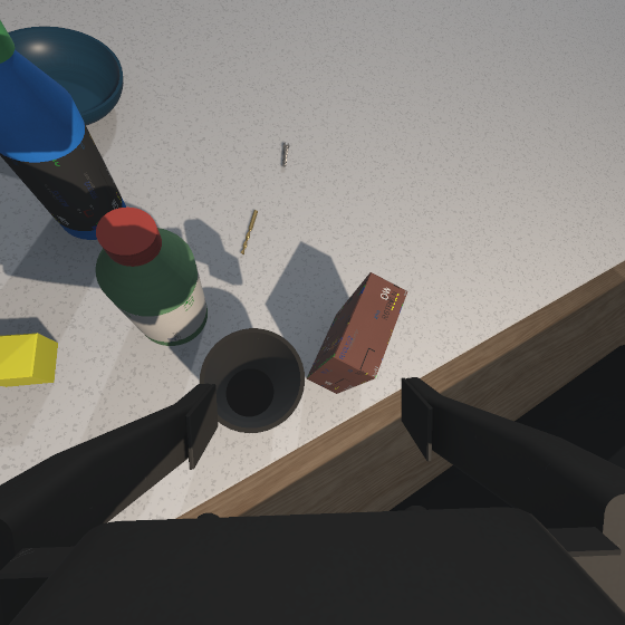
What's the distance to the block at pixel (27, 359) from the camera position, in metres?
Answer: 0.24 metres
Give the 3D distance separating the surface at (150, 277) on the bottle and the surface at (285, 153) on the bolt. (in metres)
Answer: 0.26 metres
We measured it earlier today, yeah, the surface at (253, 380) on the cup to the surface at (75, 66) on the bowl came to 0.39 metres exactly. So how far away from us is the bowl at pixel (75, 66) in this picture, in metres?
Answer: 0.36 metres
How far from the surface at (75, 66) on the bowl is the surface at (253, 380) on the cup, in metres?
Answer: 0.39 metres
